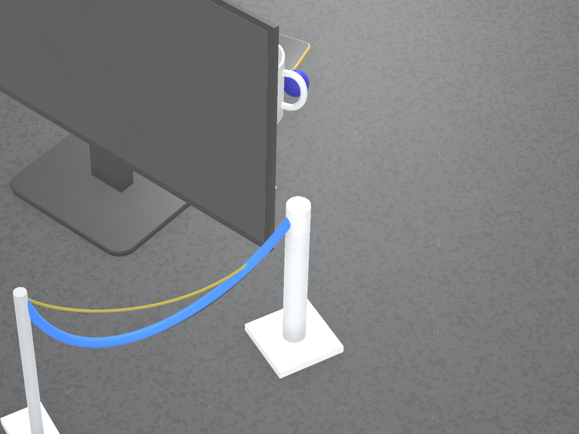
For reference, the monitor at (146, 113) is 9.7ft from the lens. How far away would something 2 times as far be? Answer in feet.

That would be 19.4ft.

